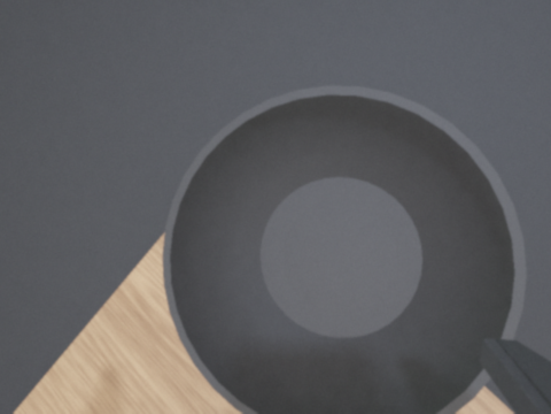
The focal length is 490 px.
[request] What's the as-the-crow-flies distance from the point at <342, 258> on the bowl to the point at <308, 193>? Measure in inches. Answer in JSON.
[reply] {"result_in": 1.1}
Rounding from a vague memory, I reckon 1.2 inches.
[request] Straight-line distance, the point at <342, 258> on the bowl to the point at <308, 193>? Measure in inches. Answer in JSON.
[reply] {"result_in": 1.1}
